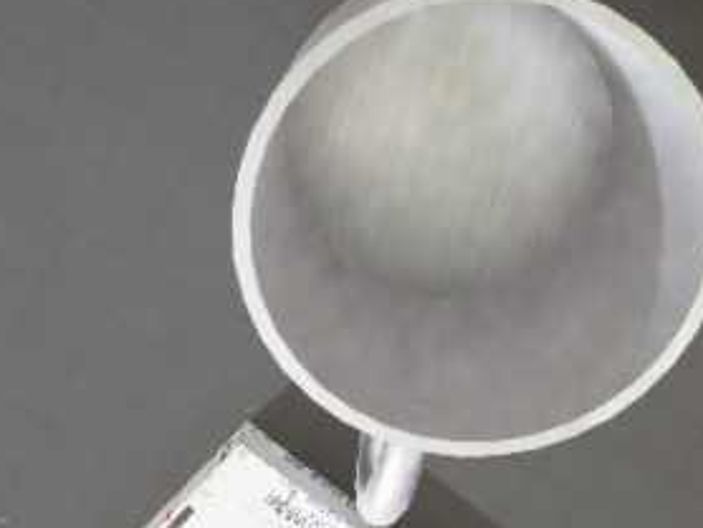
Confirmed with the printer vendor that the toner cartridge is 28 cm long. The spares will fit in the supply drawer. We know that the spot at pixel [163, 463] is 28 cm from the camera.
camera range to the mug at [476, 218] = 25 cm
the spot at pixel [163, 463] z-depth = 28 cm
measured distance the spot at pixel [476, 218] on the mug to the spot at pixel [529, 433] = 8 cm
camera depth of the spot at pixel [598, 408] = 18 cm
